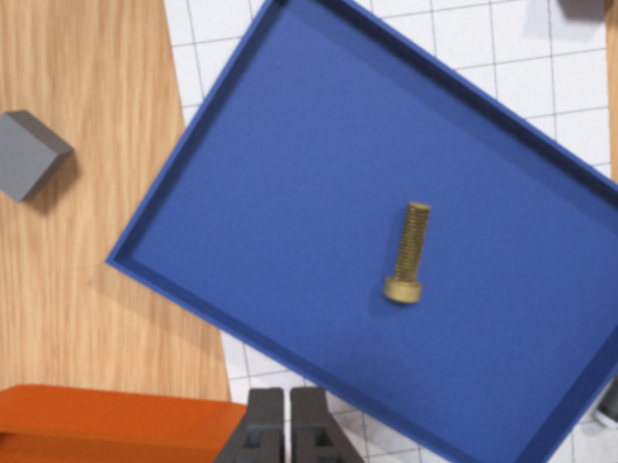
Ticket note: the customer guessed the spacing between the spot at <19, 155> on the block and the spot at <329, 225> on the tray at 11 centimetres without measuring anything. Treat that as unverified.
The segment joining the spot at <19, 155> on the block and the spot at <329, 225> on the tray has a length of 15 centimetres.
